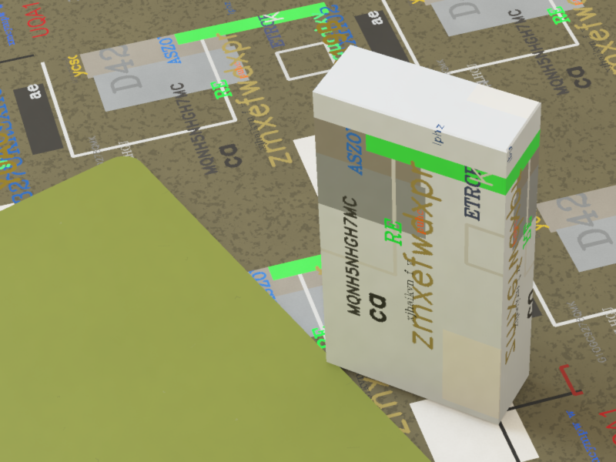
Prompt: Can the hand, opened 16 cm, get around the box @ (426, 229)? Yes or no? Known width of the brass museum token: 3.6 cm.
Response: Yes

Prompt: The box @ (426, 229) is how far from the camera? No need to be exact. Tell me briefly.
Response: Estimated at 96 cm.

